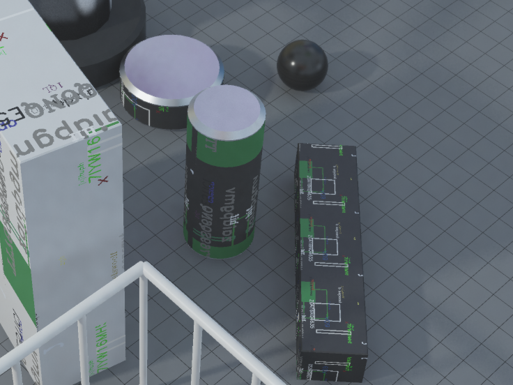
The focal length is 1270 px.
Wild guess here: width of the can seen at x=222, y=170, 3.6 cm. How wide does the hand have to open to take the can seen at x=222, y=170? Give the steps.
Depth: about 88.3 cm
Opposite edges: (186, 170), (259, 173)
Size in pixels = sqrt((259 - 186)^2 + (173 - 170)^2) = 73 px
Physical size = depth * size in pixels / focal length = 88.3 * 73 / 1270 = 5.1 cm
